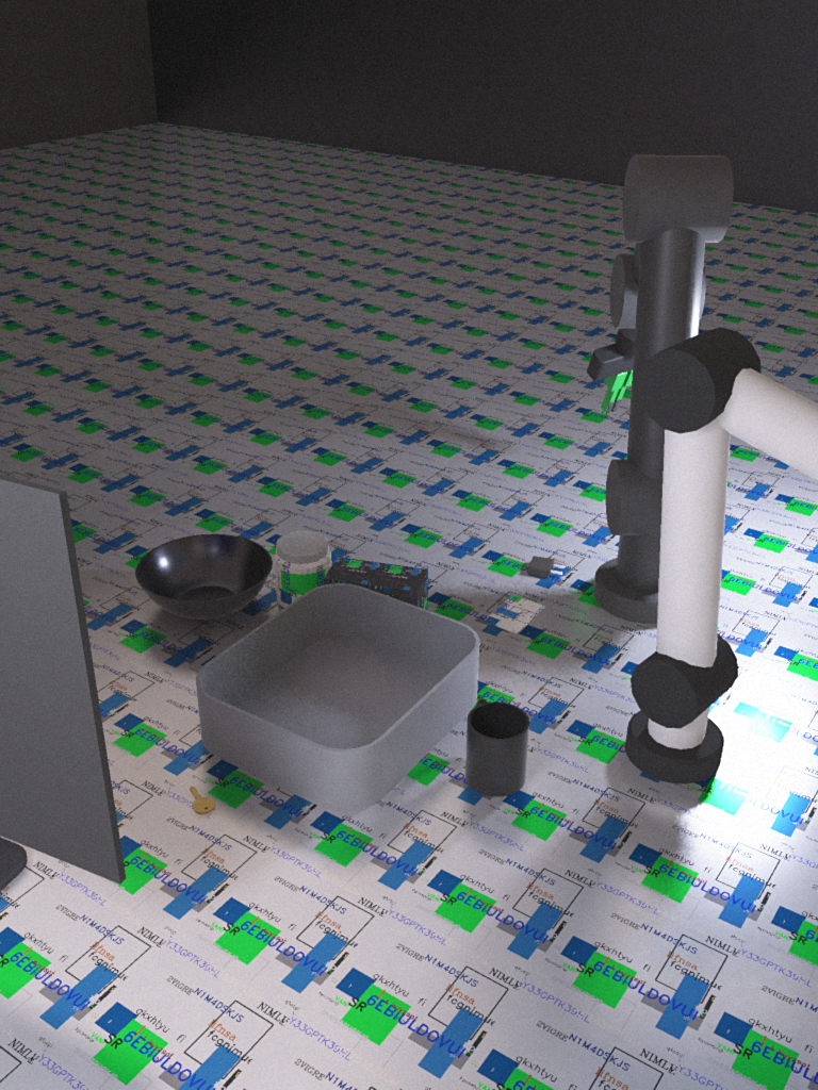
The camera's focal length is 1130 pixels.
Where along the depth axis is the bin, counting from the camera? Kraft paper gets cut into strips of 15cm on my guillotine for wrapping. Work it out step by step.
Physical span ≈ 27.8 cm
Opposite edges: (238, 641), (441, 738)
Span in pixels = sqrt((441 - 238)^2 + (738 - 641)^2) = 225 px
Depth = focal length * physical span / span in pixels = 1130 * 27.8 / 225 = 139.6 cm
